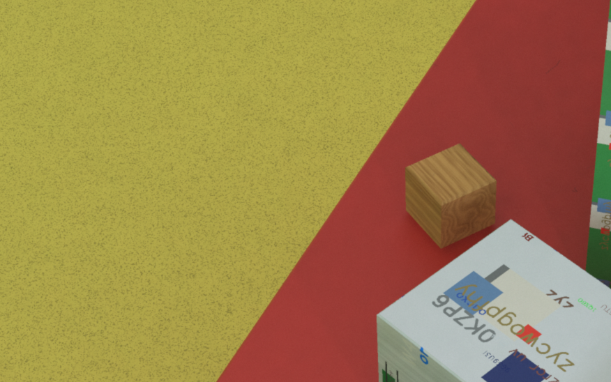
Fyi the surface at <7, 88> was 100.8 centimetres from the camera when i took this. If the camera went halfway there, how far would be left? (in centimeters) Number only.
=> 50.4
